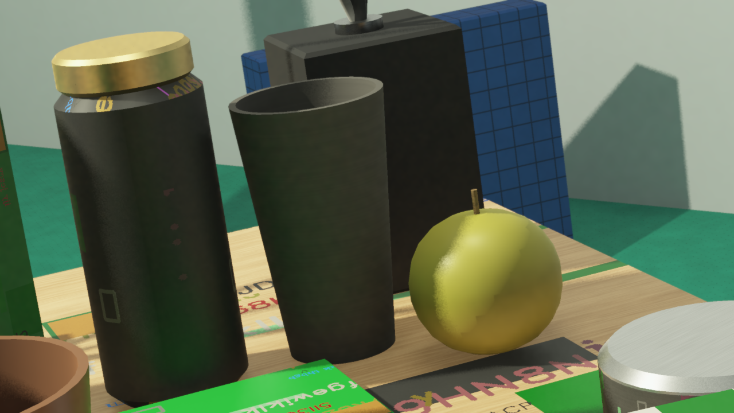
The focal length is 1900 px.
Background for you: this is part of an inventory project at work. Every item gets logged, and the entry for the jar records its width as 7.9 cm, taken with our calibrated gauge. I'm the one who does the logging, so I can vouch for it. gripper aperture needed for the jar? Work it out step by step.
Actual span = 7.9 cm (as stated)
Answer: 7.9 cm
